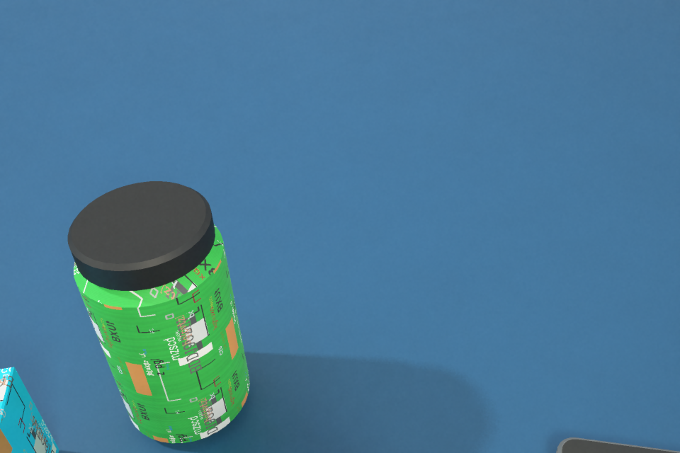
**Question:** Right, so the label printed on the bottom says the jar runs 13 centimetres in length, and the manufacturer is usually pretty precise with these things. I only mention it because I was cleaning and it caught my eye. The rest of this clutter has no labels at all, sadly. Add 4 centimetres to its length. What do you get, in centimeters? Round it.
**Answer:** 17 centimetres

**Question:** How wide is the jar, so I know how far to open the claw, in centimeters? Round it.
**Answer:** 6 centimetres

